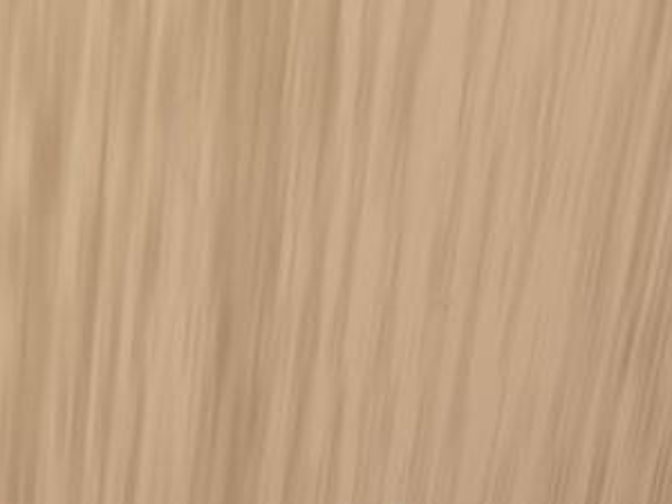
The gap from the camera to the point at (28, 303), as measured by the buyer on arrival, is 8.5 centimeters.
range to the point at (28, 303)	8.5 centimeters
